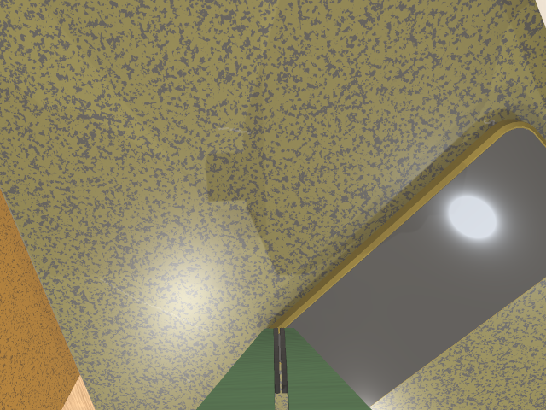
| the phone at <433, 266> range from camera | 17 cm |
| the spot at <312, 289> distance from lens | 18 cm |
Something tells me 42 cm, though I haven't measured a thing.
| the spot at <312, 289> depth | 18 cm |
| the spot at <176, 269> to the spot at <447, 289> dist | 12 cm |
